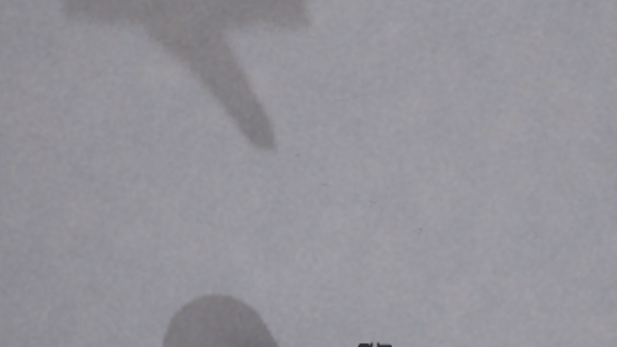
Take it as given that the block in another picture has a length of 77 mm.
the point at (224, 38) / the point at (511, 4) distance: 140 mm
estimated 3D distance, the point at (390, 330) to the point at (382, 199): 53 mm
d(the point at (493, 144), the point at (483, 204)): 26 mm
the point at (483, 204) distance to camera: 216 mm
